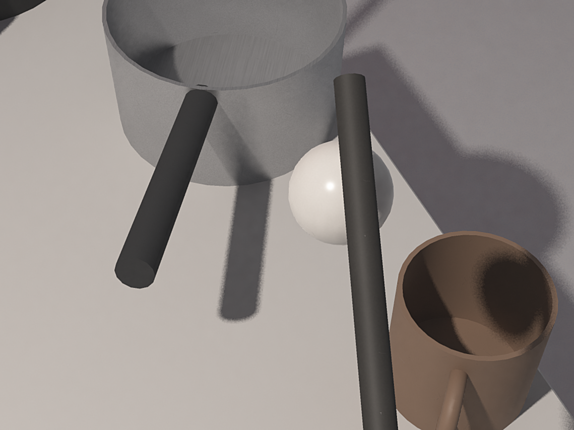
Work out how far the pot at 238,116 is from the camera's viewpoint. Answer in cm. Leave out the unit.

68.6

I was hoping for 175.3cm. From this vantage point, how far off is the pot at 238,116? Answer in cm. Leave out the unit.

68.6

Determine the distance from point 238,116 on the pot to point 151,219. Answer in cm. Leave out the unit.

14.6

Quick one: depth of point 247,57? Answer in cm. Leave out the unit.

82.3

